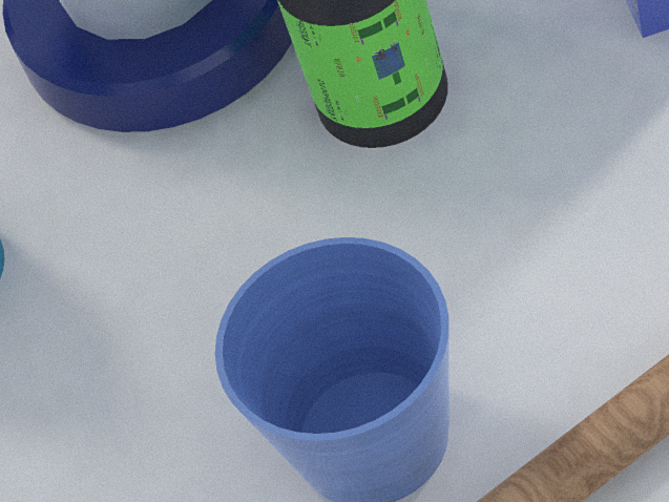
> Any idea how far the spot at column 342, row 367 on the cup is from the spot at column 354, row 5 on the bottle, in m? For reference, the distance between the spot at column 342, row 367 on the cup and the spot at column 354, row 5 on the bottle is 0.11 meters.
0.11 meters
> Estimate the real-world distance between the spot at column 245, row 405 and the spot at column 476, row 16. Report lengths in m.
0.199 meters
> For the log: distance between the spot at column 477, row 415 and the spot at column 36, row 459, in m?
0.139 meters
